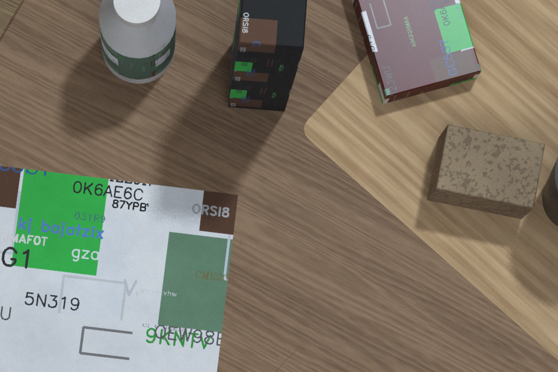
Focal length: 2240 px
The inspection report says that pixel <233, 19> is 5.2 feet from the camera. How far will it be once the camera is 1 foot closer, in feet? 4.2 feet.
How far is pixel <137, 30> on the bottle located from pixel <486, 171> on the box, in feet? About 0.8 feet.
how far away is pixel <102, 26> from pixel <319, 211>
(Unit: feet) About 0.7 feet.
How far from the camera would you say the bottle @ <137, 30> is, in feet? About 4.8 feet.
